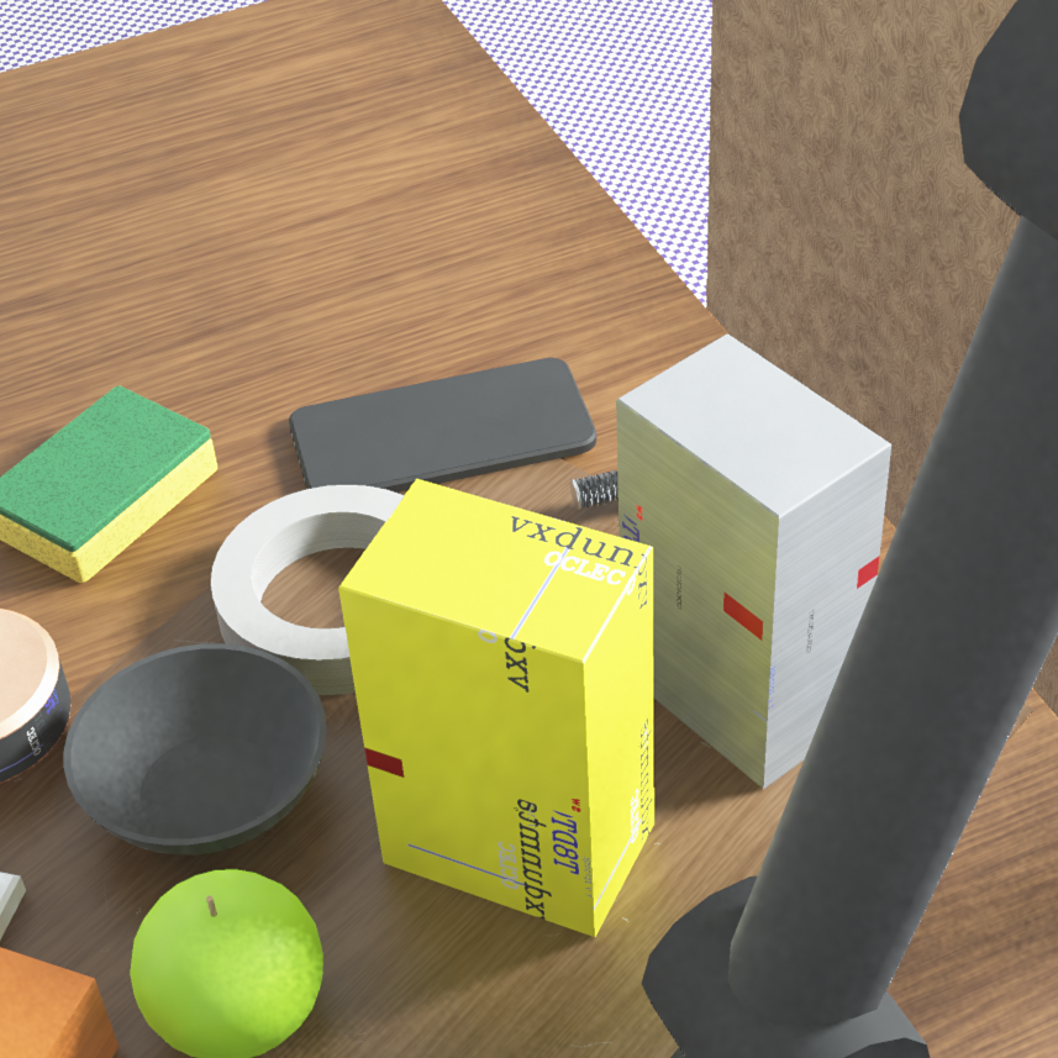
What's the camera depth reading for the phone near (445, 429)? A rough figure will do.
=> 1.05 m.
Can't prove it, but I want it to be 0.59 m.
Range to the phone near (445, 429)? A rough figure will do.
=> 1.05 m.
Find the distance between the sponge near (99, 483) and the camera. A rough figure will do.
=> 1 m.
